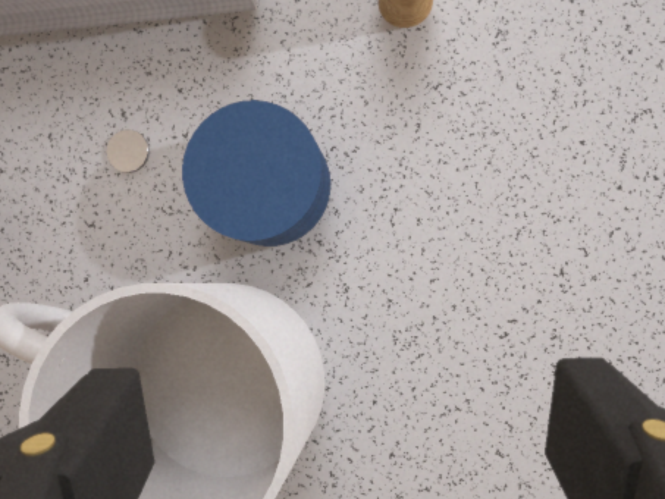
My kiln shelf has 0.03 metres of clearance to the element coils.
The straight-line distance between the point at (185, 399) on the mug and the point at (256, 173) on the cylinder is 0.104 metres.
